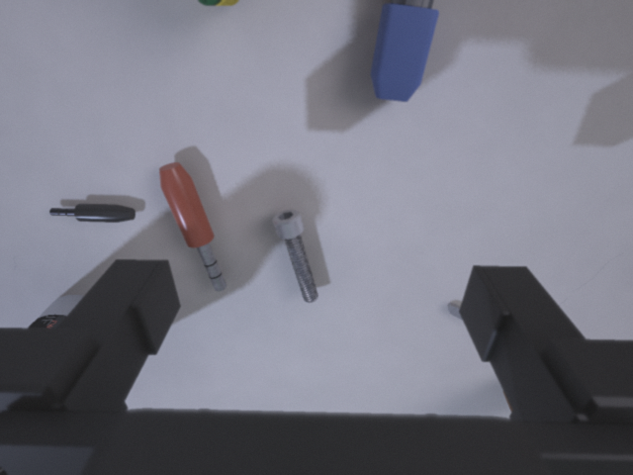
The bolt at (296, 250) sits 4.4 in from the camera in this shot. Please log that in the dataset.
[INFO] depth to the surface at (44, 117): 3.9 in
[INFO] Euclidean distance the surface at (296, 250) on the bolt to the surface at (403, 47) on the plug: 2.5 in
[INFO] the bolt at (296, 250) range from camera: 4.4 in
